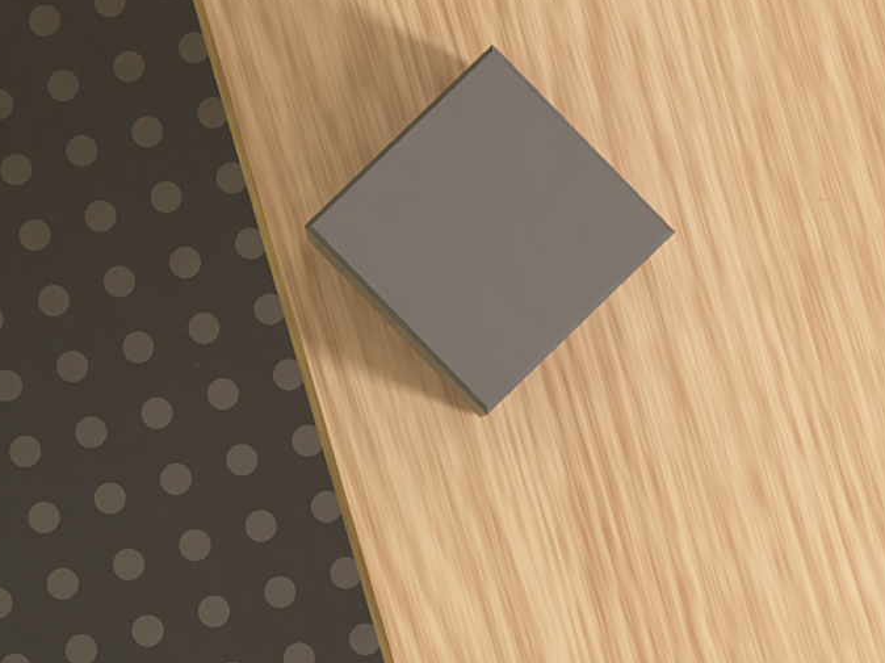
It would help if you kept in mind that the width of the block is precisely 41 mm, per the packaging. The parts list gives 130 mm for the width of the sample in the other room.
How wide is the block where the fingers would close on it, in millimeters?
41
